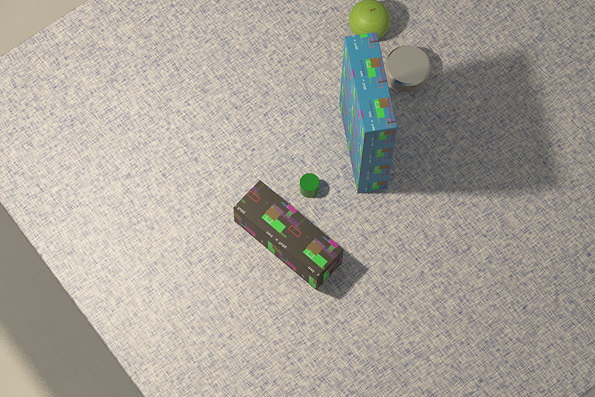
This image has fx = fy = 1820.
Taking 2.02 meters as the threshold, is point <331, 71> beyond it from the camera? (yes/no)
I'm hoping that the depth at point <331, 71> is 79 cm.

Yes.

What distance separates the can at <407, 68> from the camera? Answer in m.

3.43 meters.

